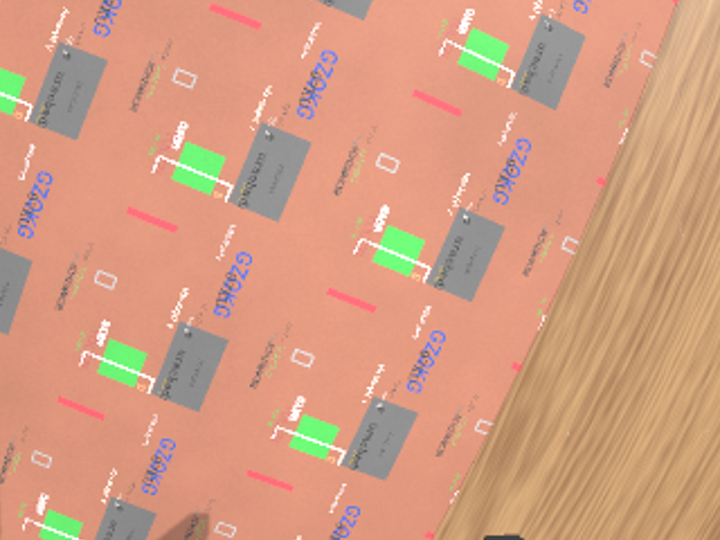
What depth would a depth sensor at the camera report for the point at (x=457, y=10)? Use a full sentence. Seen from the camera, the point at (x=457, y=10) lies at a depth of 0.192 m.
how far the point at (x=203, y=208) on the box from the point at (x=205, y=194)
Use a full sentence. Taking depth into account, the point at (x=203, y=208) on the box and the point at (x=205, y=194) are 0.003 m apart.
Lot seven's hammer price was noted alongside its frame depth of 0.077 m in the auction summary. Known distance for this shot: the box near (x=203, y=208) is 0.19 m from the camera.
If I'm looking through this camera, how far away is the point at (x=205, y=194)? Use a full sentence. Measured from the camera, the point at (x=205, y=194) is 0.189 m away.
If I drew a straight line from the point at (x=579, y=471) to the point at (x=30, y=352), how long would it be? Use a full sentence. From the point at (x=579, y=471) to the point at (x=30, y=352) it is 0.173 m.
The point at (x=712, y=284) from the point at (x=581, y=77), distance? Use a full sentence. Between the point at (x=712, y=284) and the point at (x=581, y=77), the distance is 0.098 m.
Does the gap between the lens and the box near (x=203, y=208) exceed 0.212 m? No.
